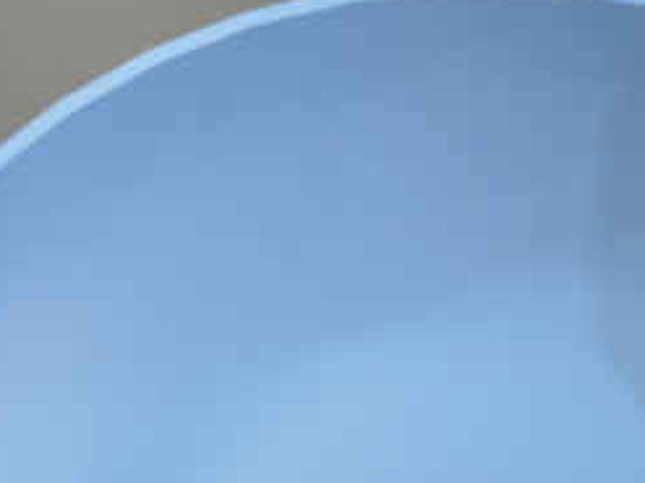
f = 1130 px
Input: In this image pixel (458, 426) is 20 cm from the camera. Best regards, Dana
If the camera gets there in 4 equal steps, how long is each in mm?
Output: 50 mm.
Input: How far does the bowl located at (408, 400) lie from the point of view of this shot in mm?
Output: Approximately 203 mm.
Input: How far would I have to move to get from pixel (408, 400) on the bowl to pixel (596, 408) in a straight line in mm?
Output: Approximately 31 mm.
